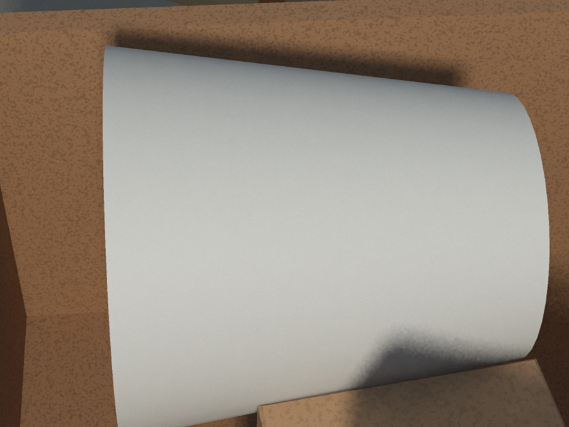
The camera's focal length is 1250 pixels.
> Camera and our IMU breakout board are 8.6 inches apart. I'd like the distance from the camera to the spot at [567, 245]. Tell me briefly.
It's roughly 15.8 inches from the lens.
